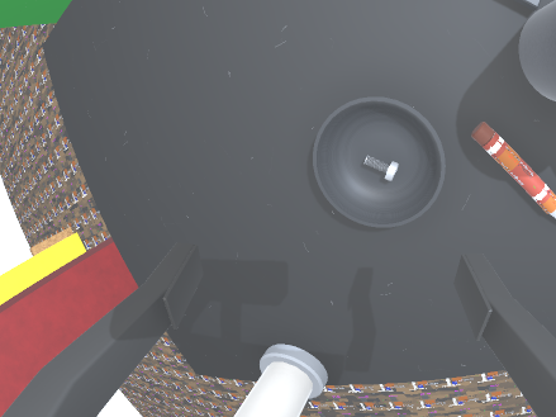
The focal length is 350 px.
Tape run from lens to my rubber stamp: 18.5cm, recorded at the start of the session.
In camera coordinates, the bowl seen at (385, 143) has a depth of 26cm.
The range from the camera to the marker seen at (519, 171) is 20.7cm.
